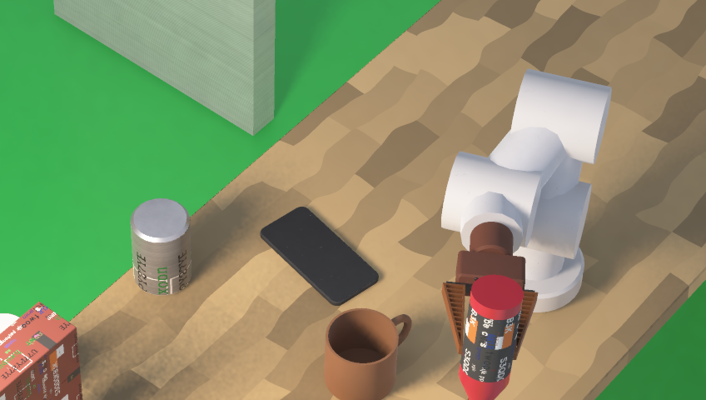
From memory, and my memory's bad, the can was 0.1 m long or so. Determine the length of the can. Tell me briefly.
About 0.13 m.
